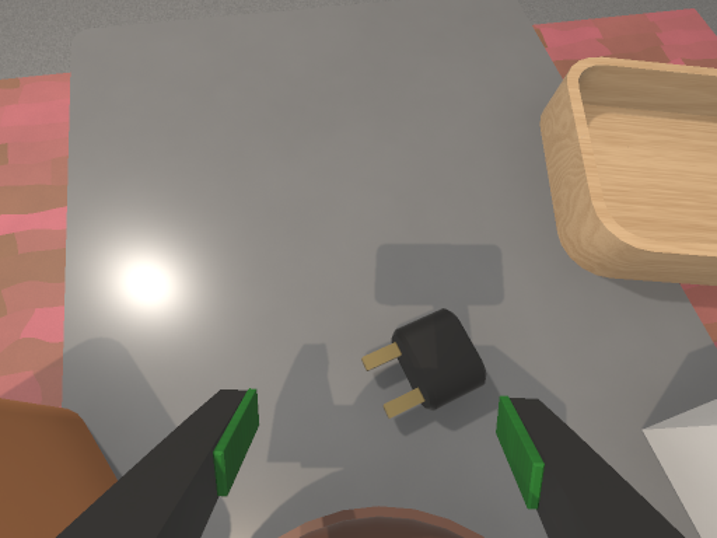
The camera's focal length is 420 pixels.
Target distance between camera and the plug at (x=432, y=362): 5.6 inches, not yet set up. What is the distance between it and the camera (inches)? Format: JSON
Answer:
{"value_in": 6.9}
